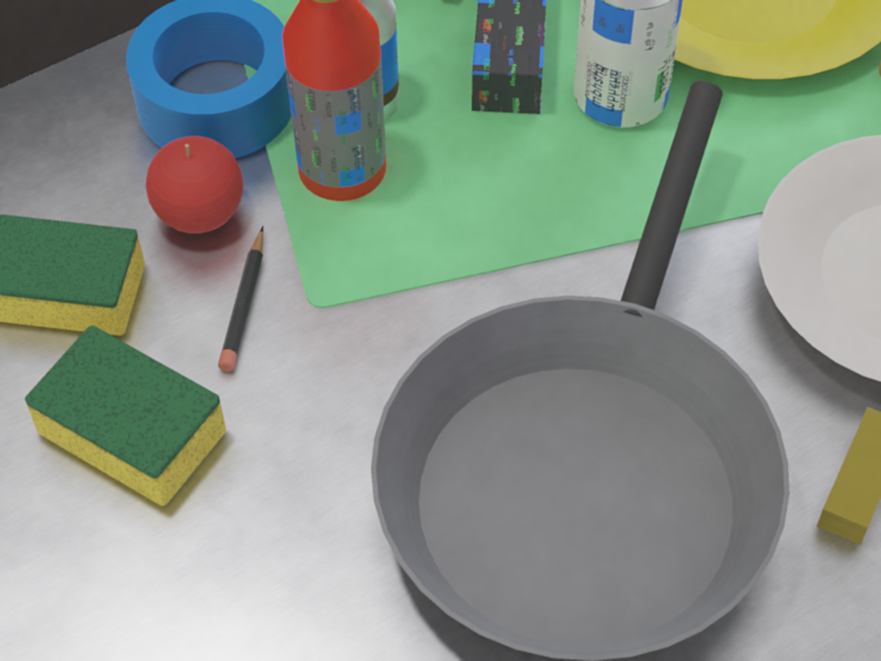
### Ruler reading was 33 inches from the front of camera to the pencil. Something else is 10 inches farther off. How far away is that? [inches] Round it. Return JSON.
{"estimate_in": 43}

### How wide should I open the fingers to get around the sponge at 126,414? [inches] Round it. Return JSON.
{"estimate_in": 2}

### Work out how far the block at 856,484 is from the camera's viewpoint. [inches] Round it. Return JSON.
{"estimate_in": 30}

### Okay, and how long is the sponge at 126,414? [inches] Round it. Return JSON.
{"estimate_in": 3}

